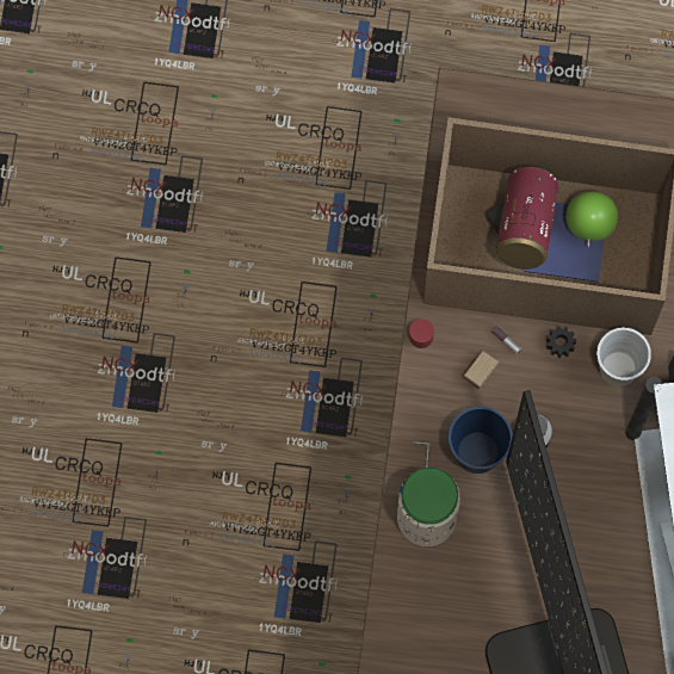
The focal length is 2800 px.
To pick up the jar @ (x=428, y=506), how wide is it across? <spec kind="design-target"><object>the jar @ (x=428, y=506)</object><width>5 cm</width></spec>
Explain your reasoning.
Distance ≈ 343.2 cm
Endpoints: (399, 504), (457, 509)
Span in pixels = √((457 - 399)² + (509 - 504)²) = 58 px
Physical span = distance · span in pixels / focal length = 343.2 · 58 / 2800 = 7.1 cm
